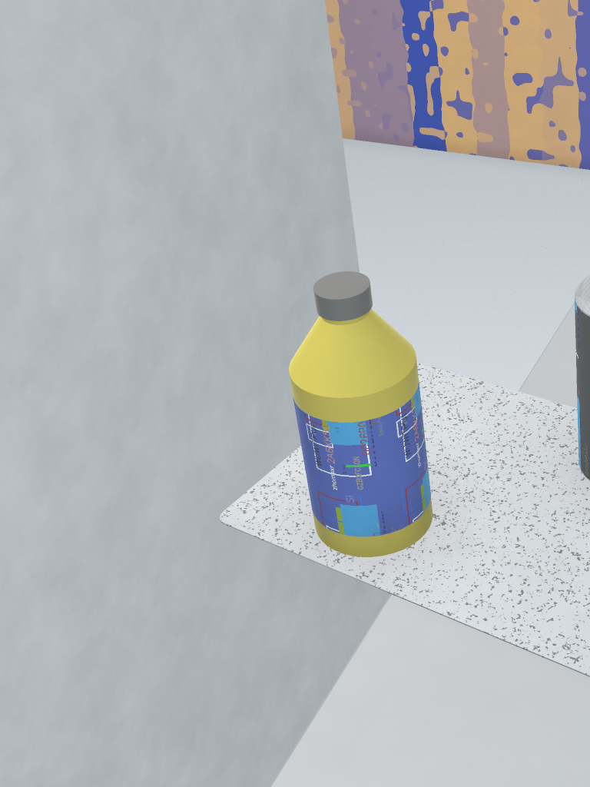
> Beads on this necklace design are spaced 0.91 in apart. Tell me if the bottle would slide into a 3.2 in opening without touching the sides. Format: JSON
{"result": true}
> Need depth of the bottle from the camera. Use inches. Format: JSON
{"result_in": 27}
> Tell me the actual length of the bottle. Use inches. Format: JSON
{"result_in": 6.5}
